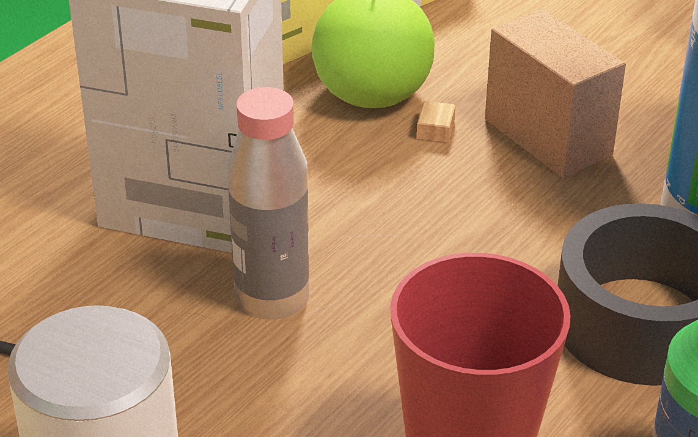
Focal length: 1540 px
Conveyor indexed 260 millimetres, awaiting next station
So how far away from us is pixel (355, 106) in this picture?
~1049 millimetres
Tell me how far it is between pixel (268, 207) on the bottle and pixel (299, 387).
~100 millimetres
